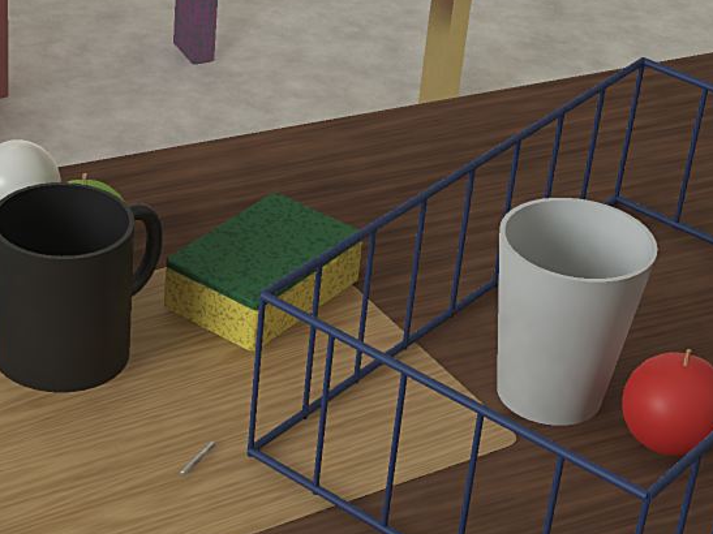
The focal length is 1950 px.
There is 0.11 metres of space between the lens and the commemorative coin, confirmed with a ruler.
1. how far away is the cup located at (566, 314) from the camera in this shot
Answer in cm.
about 110.5 cm
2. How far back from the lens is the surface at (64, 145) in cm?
about 310.7 cm
